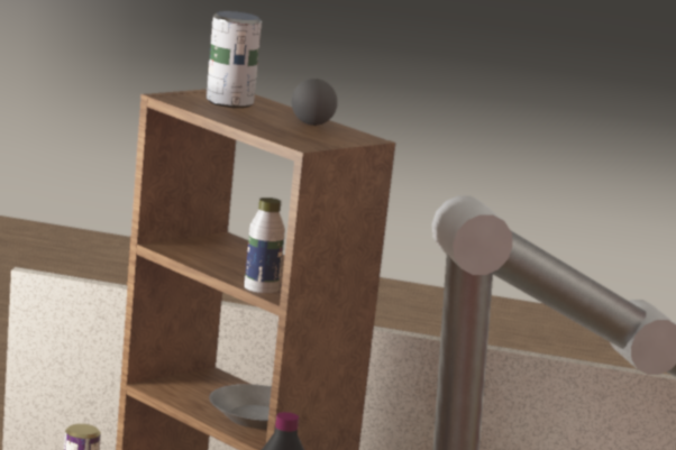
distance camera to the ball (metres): 2.87
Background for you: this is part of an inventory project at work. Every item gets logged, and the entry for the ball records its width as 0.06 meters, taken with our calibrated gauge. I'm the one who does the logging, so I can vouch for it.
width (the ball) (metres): 0.06
